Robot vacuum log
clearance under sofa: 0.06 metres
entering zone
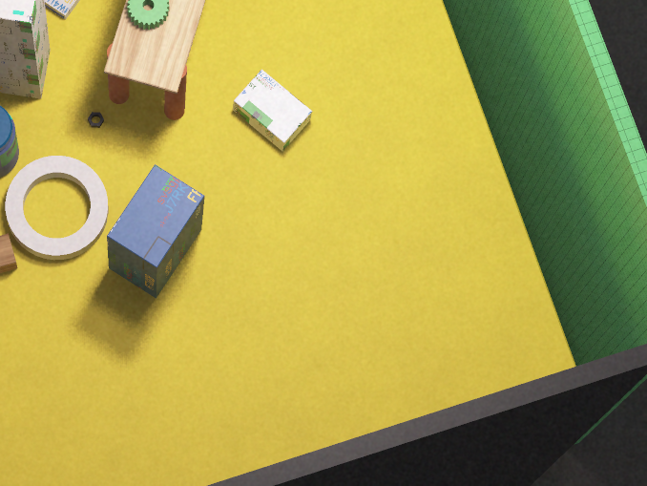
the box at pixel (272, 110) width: 0.06 metres
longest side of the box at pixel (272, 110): 0.08 metres
